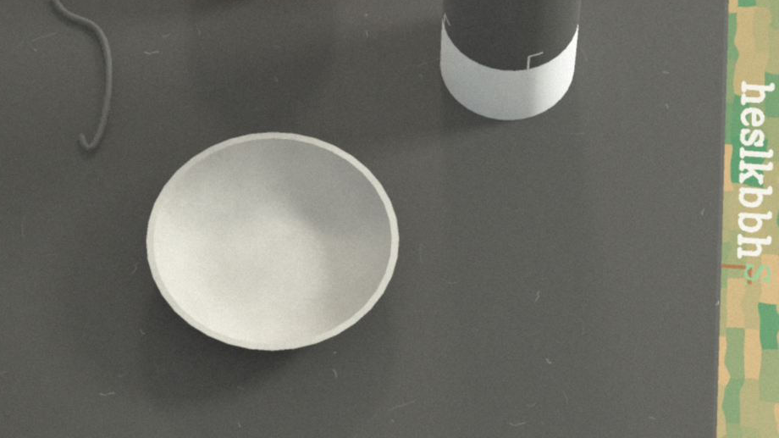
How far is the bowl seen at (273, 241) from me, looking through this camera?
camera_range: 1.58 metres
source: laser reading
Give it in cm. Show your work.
Distance from the camera = 158.0 cm, as given
There's nothing to calculate: the depth is 158.0 cm.
